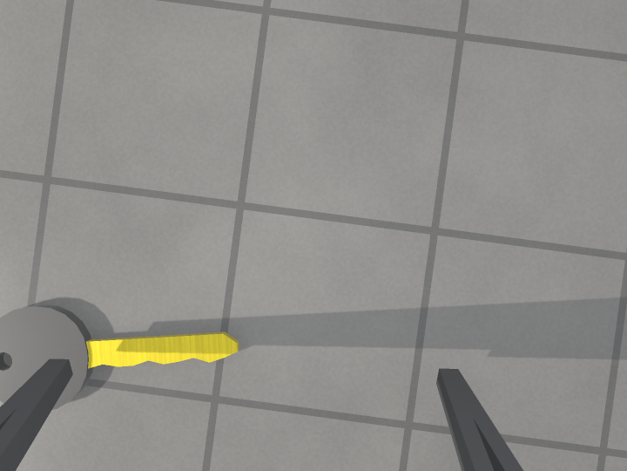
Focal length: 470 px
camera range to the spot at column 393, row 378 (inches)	4.2
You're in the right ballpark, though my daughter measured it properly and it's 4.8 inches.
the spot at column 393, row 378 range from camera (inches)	4.8
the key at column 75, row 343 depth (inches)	4.7
